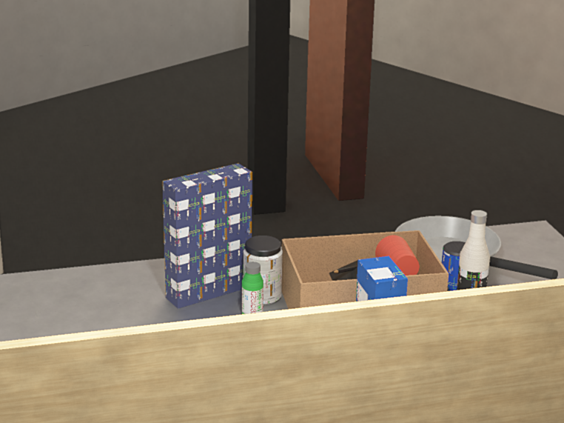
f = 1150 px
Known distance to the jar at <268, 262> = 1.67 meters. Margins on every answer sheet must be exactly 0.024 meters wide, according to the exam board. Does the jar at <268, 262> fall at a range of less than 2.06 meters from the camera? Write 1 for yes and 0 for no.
1

